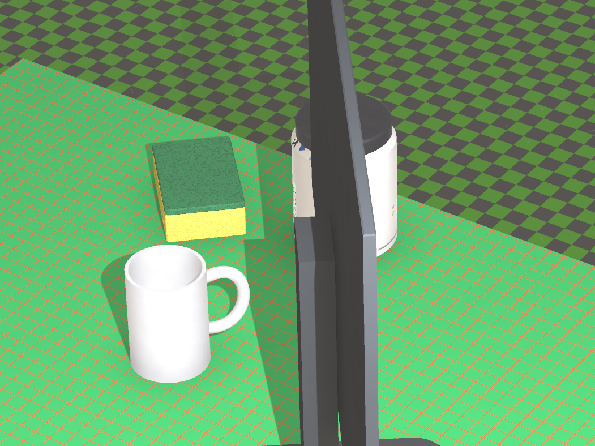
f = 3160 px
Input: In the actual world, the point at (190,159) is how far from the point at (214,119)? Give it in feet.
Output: Roughly 4.9 feet
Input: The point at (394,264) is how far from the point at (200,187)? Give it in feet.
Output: Roughly 0.6 feet
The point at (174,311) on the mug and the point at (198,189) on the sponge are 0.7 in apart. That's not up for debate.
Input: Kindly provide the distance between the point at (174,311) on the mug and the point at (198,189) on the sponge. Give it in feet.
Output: Roughly 0.7 feet. The 0.7 in figure must have the wrong number or unit.
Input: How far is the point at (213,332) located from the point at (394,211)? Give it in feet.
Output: Roughly 0.7 feet
